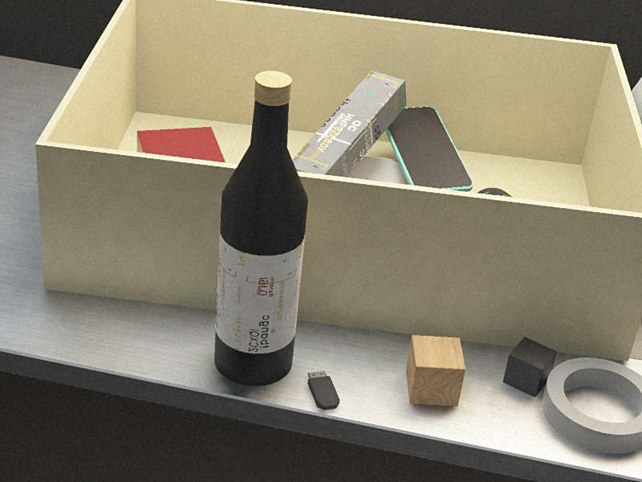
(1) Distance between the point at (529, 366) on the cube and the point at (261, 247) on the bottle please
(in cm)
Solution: 29.1 cm
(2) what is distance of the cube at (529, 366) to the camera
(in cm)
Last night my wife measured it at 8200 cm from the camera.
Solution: That 8200 cm doesn't fit this picture. I'd estimate 108.4 cm.
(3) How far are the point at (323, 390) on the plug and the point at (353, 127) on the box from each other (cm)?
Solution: 35.7 cm
